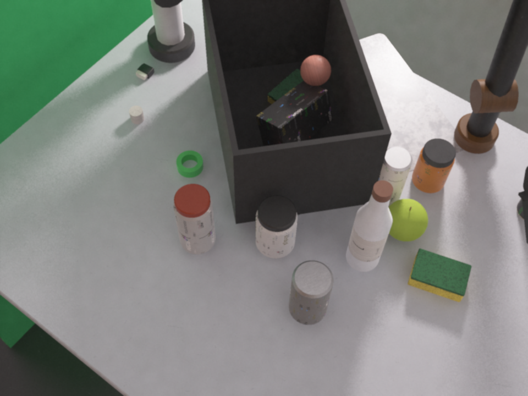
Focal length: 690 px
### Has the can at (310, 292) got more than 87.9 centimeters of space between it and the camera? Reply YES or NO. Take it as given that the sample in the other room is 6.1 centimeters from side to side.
YES.

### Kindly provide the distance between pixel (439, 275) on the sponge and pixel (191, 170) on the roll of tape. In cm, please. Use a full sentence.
Pixel (439, 275) on the sponge and pixel (191, 170) on the roll of tape are 49.5 centimeters apart.

